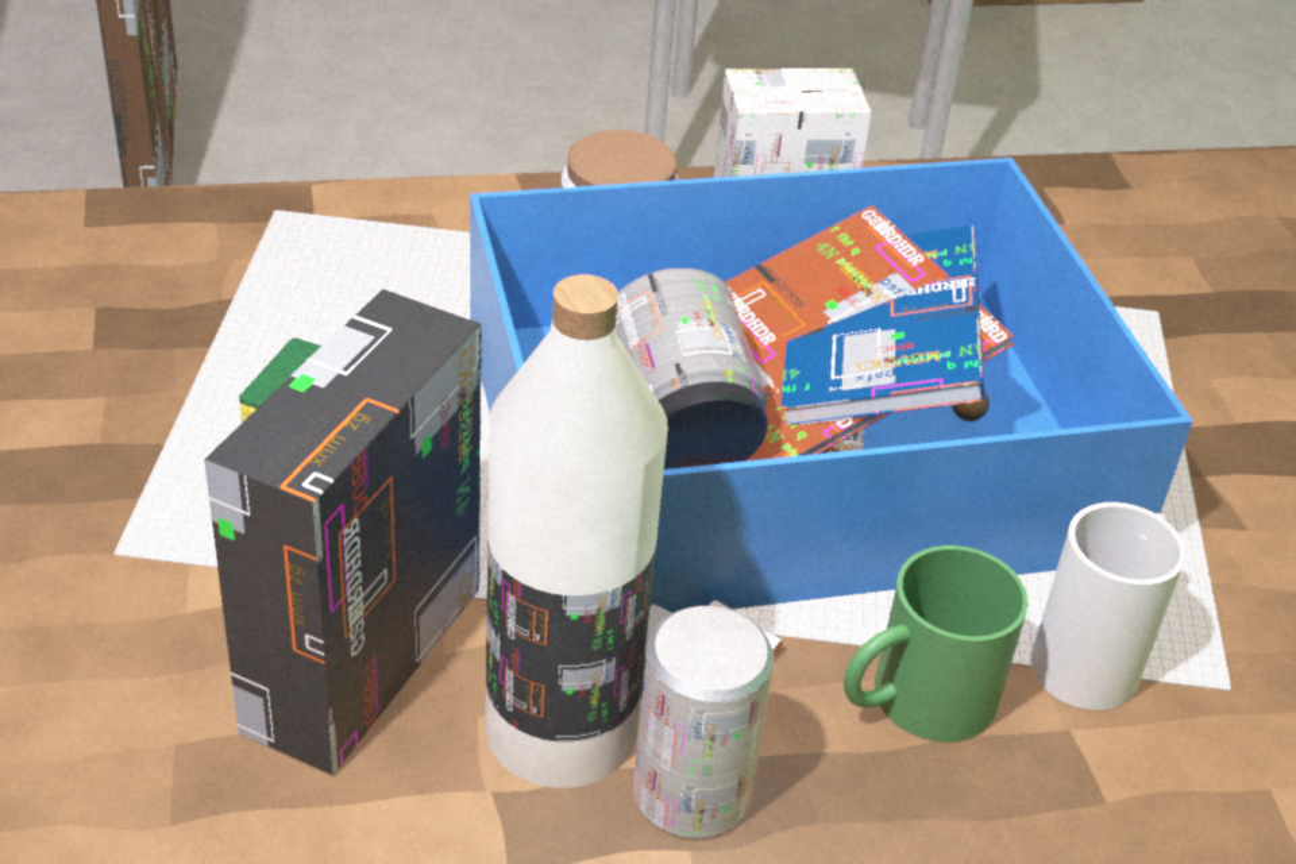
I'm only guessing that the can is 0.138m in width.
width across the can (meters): 0.064
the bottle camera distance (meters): 0.878
